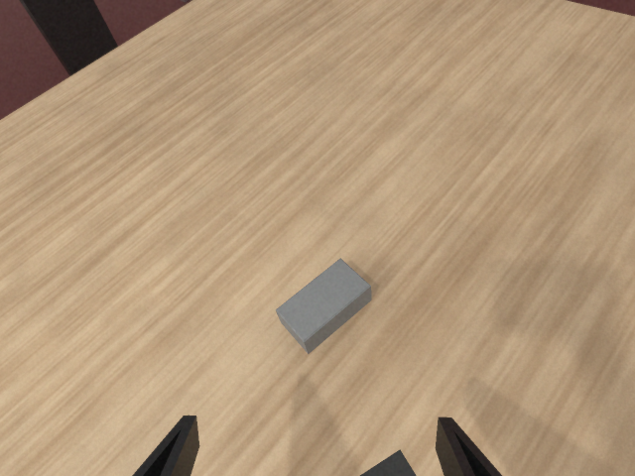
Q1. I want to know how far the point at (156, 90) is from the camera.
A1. 16.5 inches

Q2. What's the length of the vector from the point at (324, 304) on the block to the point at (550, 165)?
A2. 7.7 inches

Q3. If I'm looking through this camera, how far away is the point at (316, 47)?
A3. 16.9 inches

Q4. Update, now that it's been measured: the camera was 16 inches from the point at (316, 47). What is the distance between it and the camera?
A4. 16 inches

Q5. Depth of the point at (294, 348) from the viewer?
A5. 9.5 inches

